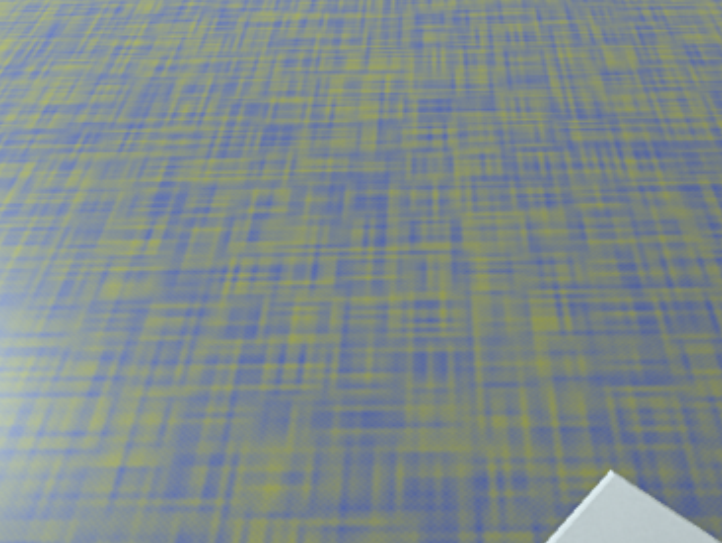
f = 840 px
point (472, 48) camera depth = 243 mm.
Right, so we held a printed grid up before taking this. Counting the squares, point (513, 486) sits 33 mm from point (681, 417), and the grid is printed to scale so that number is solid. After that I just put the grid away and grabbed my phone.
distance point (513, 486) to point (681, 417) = 33 mm.
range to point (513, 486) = 135 mm.
